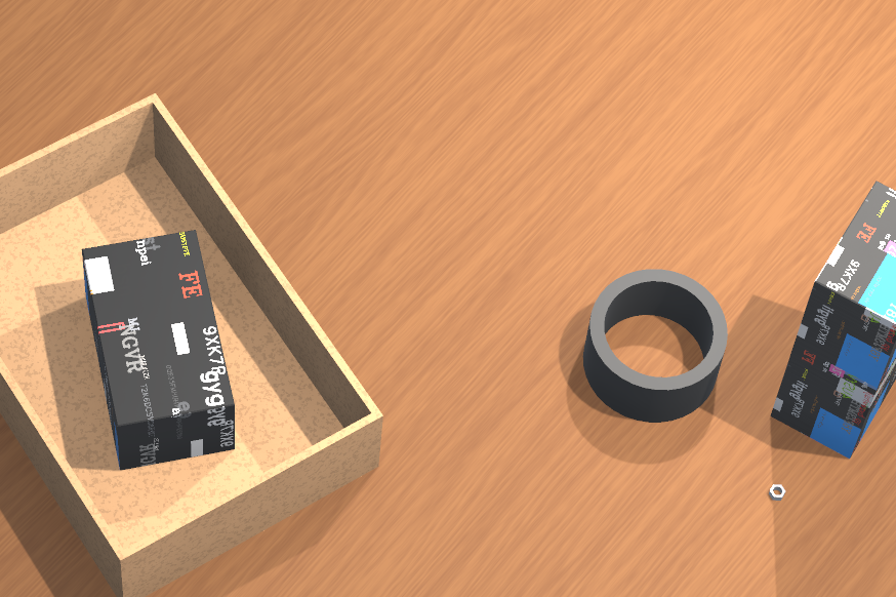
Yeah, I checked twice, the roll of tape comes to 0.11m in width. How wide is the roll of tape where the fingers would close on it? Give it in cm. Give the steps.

Real span ~ 11.0 cm, as given
Answer: 11.0 cm
